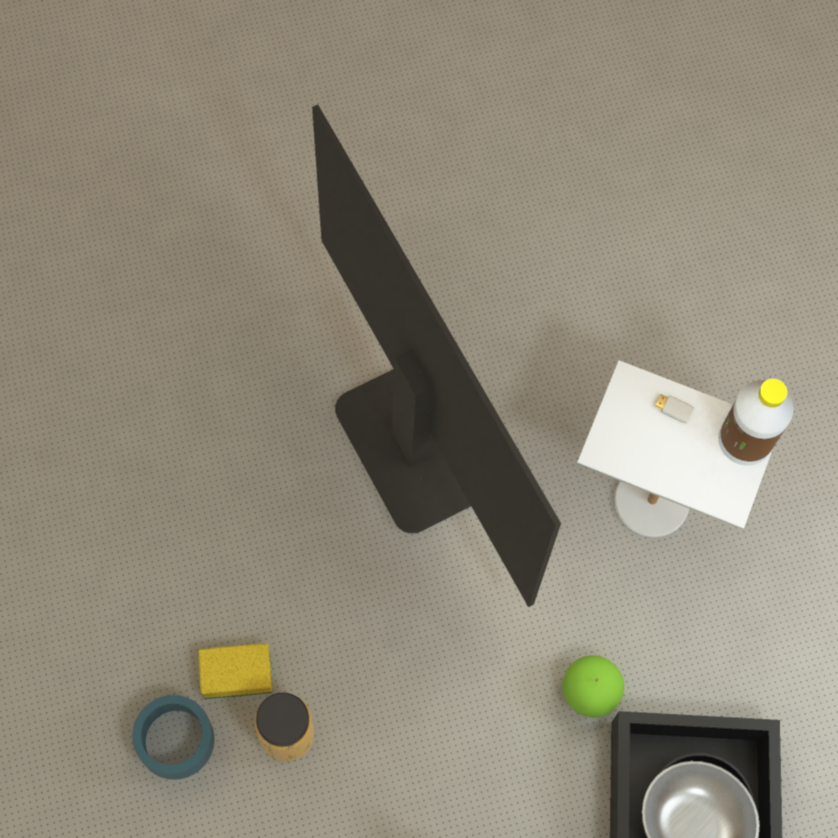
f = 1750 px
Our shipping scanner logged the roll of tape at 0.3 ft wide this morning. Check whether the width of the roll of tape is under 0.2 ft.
No
